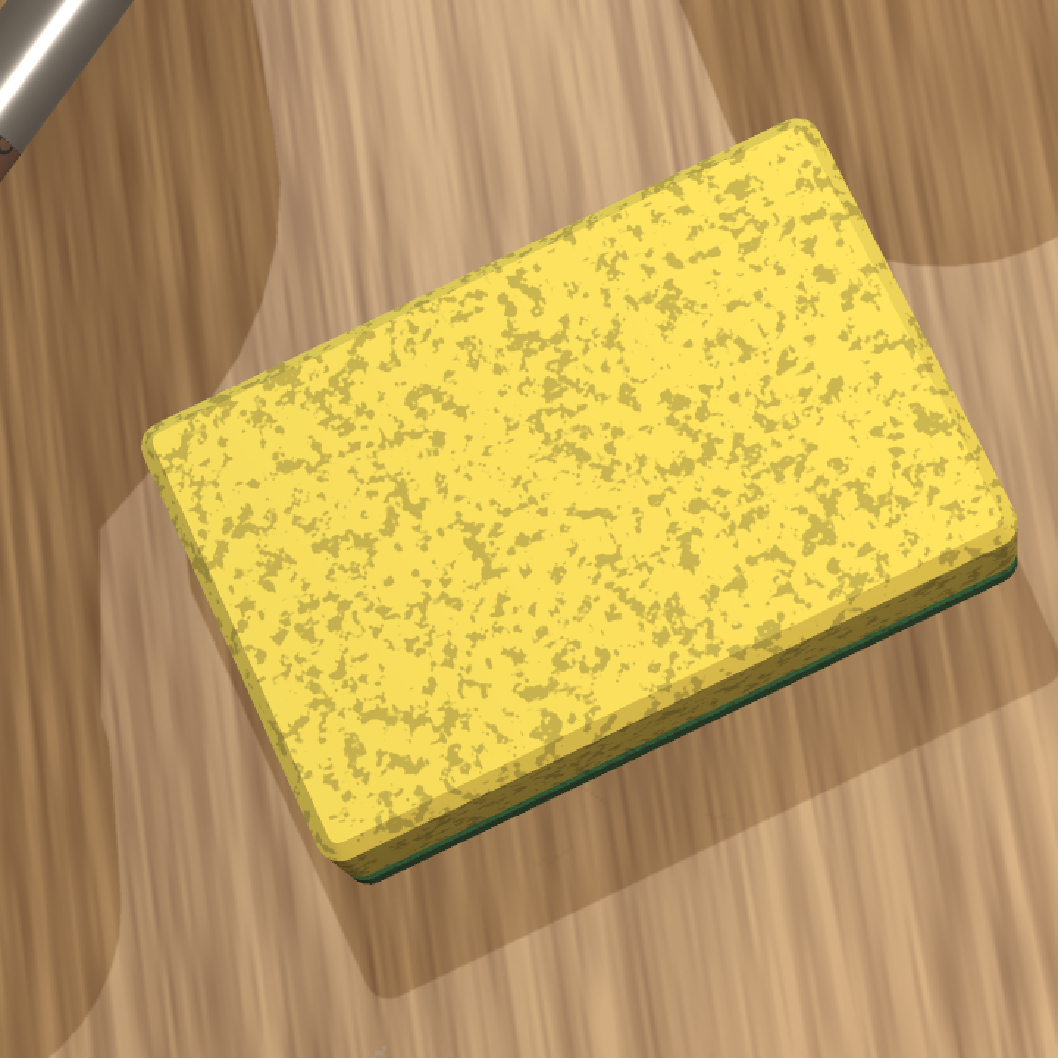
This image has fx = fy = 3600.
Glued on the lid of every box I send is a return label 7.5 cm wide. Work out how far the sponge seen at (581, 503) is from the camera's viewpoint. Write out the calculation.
Real span ≈ 9.9 cm
Opposite edges: (239, 666), (925, 336)
Apparent span = sqrt((925 - 239)^2 + (666 - 336)^2) = 761 px
Depth = focal length * real span / apparent span = 3600 * 9.9 / 761 = 46.8 cm
